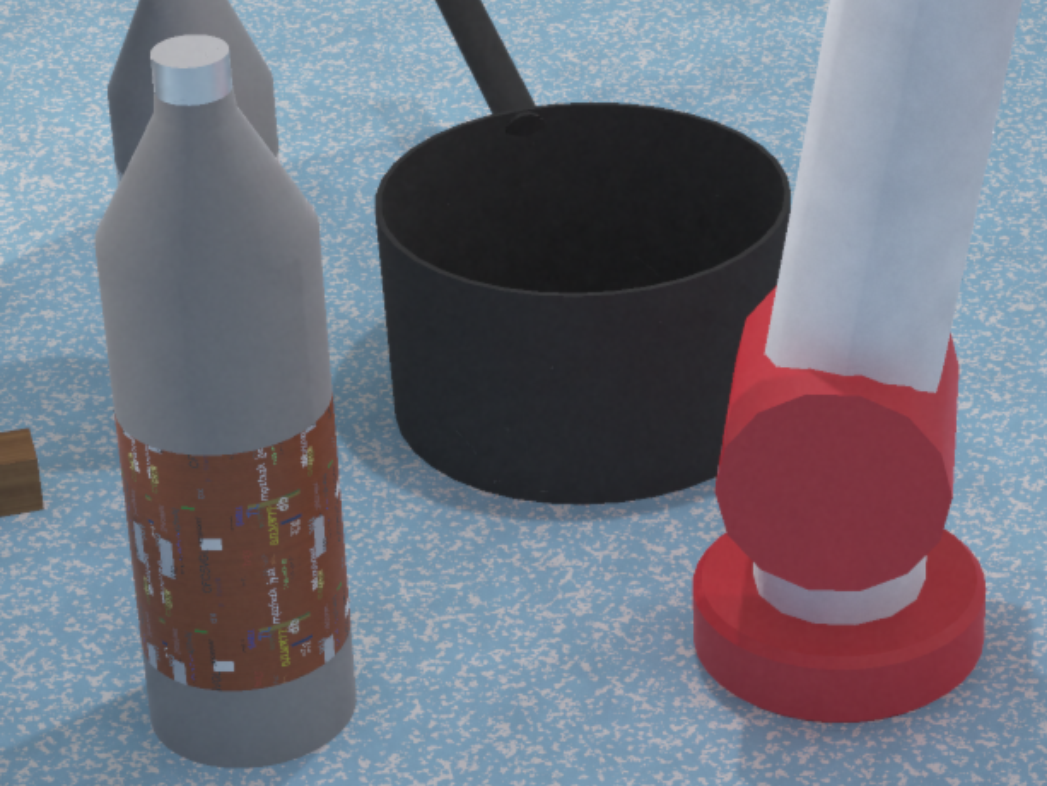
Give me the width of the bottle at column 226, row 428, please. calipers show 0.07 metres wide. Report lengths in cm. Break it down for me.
Actual size ≈ 7.0 cm (as stated)
There's nothing to calculate: the width is 7.0 cm.
